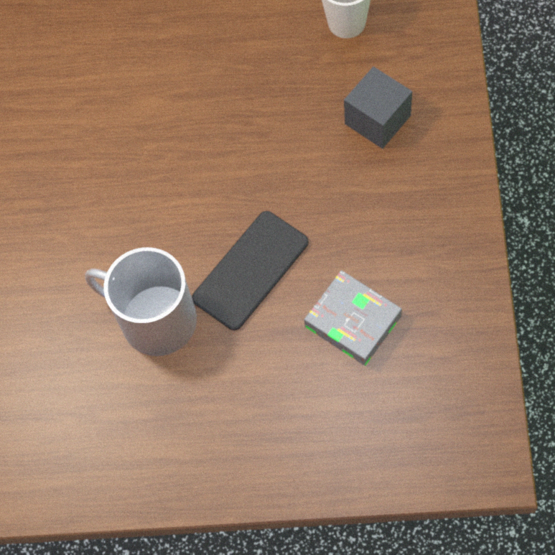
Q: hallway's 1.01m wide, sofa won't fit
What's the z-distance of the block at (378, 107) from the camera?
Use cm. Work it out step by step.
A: Real size ~ 7.4 cm
Endpoints: (352, 90), (403, 123)
Apparent size = sqrt((403 - 352)**2 + (123 - 90)**2) = 61 px
Focal length ~ 1300 px
Distance from the camera = focal length * real size / apparent size = 1300 * 7.4 / 61 = 157.7 cm
